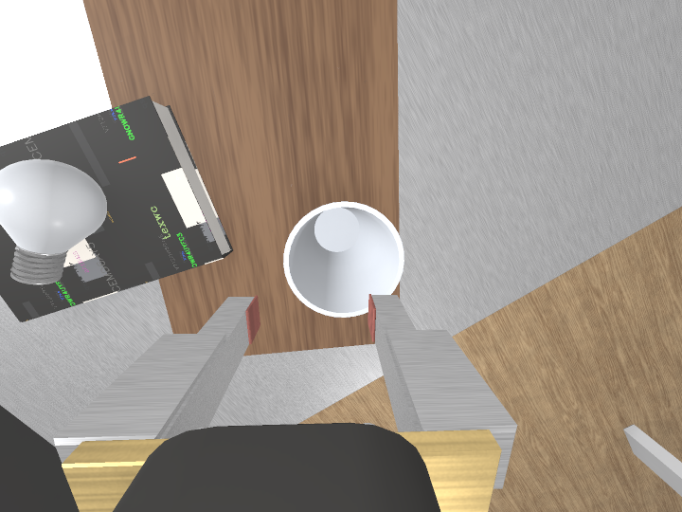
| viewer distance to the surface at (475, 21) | 22 cm. |
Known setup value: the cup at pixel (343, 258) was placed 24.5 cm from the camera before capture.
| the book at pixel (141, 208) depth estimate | 21.8 cm. |
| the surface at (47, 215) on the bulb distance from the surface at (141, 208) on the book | 5.6 cm. |
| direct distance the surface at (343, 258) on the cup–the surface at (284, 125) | 12.4 cm. |
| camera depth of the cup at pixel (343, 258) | 24.5 cm. |
